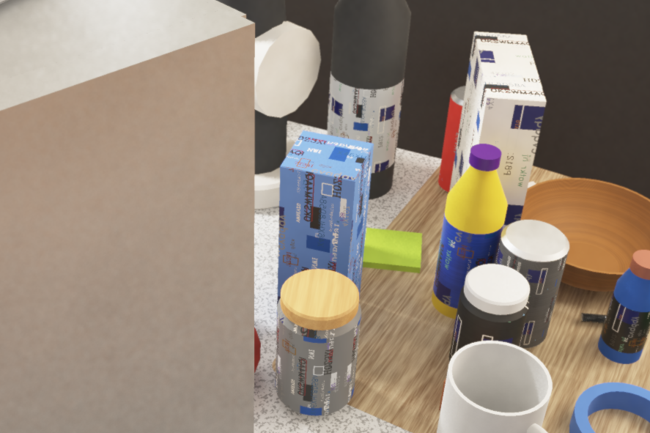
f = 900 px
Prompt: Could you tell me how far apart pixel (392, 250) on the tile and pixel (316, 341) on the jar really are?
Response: ~0.282 meters

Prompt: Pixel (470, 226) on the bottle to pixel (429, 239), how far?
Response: ~0.186 meters

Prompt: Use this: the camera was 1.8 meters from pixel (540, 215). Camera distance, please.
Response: 1.8 meters

